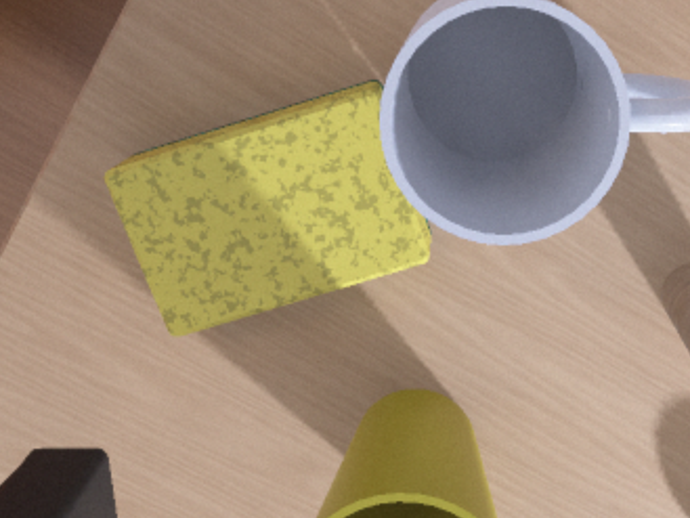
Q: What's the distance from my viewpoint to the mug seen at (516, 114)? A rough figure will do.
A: It's 0.39 m away.
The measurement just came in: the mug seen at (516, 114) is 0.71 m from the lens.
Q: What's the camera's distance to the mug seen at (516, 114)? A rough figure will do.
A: That's given as 0.71 m.
